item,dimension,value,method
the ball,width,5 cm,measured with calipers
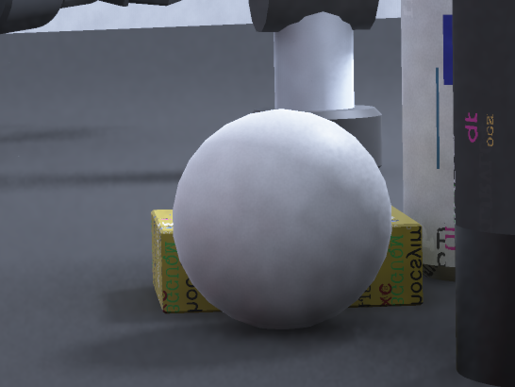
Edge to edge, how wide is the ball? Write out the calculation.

Real size = 5.0 cm (from the question)
There's nothing to calculate: the width is 5.0 cm.
